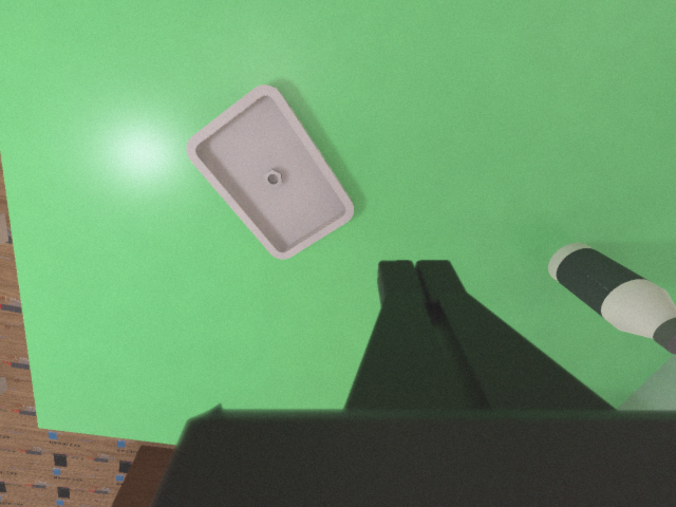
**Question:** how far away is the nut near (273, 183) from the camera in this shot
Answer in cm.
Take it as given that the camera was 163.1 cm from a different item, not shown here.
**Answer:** Approximately 31.9 cm

